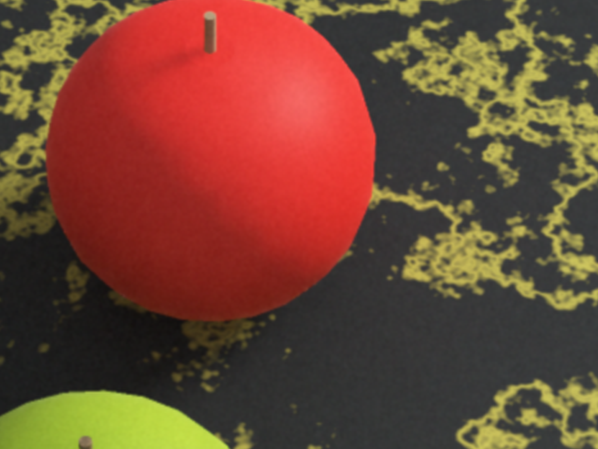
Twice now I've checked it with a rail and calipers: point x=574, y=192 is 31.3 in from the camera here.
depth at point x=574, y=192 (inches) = 31.3
